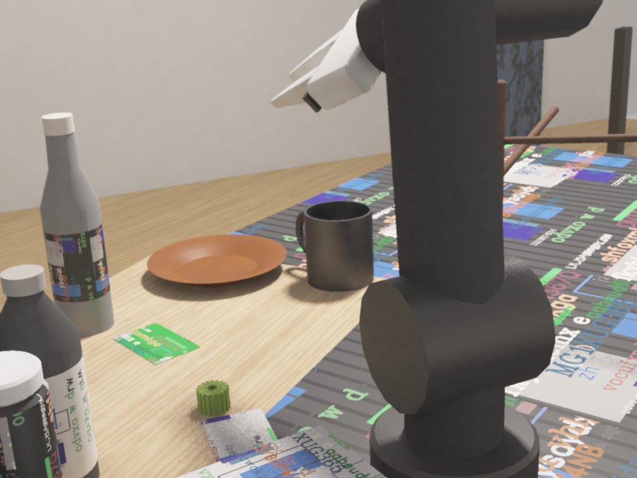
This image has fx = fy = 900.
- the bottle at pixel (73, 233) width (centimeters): 5.9
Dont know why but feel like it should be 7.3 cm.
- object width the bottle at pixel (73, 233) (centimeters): 5.9
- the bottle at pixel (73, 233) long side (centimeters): 23.5
